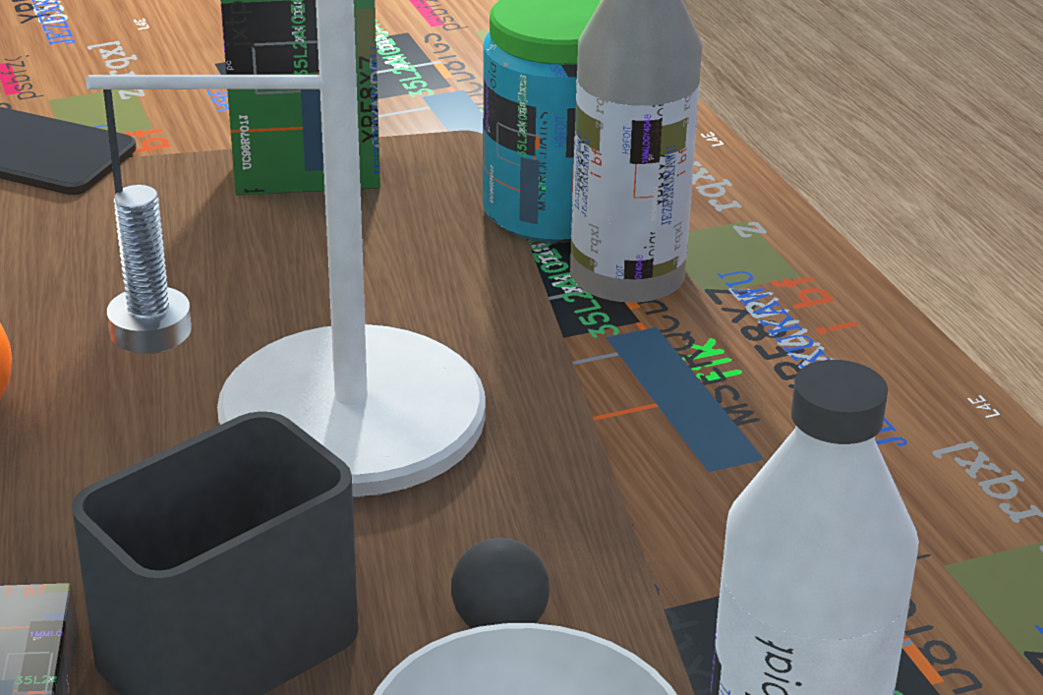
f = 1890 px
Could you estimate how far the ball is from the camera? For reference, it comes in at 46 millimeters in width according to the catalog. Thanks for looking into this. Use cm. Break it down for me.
Physical size = 4.6 cm (as stated)
Opposite edges: (451, 586), (547, 577)
Apparent size = sqrt((547 - 451)**2 + (586 - 577)**2) = 96 px
Depth = focal length * physical size / apparent size = 1890 * 4.6 / 96 = 90.6 cm
